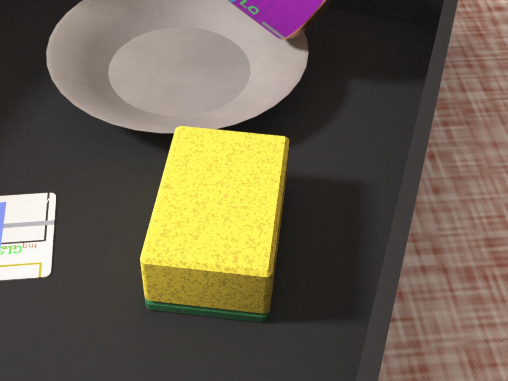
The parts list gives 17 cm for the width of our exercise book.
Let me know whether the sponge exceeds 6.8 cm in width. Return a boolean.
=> False
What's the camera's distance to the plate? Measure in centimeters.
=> 48.3
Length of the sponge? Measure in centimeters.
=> 9.2
